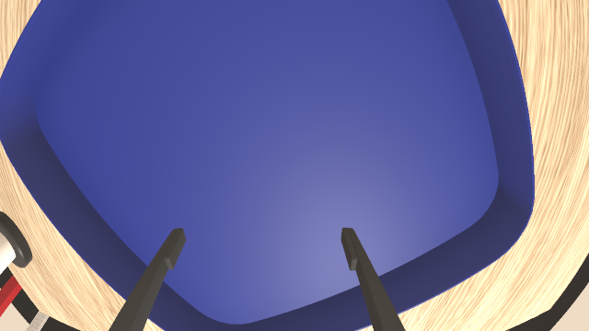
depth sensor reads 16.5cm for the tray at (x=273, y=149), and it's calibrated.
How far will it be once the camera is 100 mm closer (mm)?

65 mm

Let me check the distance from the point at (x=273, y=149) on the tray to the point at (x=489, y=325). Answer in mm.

445 mm

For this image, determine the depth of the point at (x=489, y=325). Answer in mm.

290 mm

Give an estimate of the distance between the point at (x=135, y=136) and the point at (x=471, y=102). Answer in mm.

234 mm

